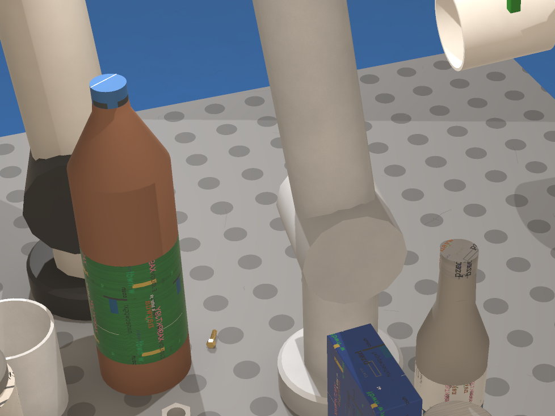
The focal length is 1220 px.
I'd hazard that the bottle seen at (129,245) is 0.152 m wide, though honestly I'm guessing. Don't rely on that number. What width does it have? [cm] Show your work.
Depth ≈ 106.2 cm
Endpoints: (79, 242), (177, 226)
Apparent span = √((177 − 79)² + (242 − 226)²) = 99 px
Physical span = depth × apparent span ÷ focal length = 106.2 × 99 ÷ 1220 = 8.6 cm
